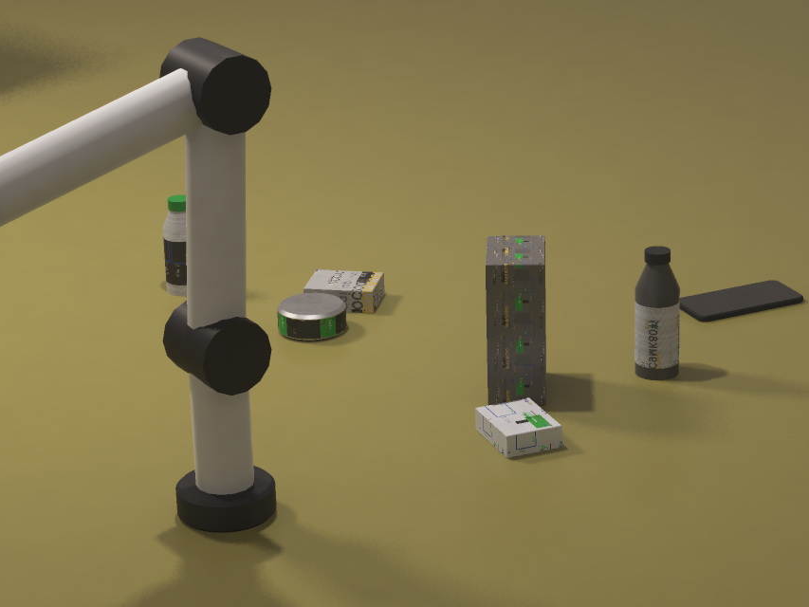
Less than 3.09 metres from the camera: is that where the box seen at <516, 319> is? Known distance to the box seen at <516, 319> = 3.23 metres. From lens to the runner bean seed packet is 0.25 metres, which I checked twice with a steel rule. no
